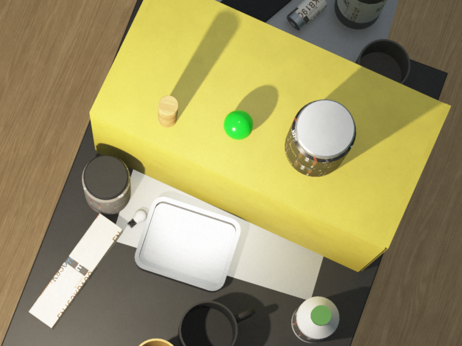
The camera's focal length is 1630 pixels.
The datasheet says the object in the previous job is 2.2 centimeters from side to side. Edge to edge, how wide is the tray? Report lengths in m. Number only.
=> 0.15
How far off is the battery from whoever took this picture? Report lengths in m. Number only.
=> 2.62
